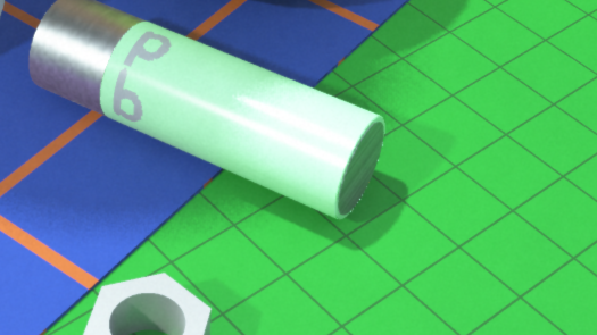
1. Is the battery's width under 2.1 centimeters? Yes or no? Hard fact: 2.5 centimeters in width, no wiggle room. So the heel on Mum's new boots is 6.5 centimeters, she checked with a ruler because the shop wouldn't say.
No
